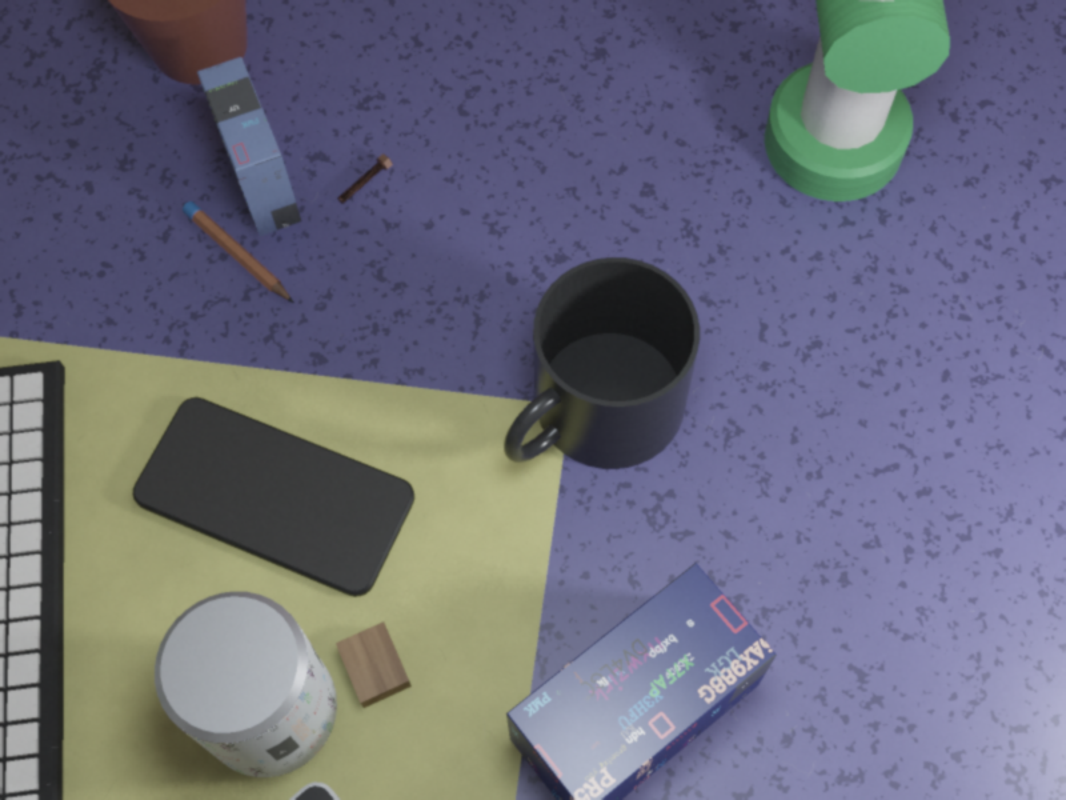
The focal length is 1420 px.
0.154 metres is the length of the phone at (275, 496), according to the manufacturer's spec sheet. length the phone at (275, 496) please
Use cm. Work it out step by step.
Physical size = 15.4 cm, as given
Answer: 15.4 cm
